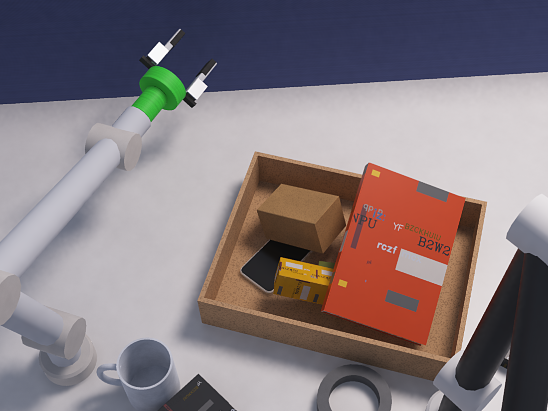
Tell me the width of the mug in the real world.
0.3 feet
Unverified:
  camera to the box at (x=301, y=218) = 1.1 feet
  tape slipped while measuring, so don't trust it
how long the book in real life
0.8 feet
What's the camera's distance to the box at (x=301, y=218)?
4.3 feet
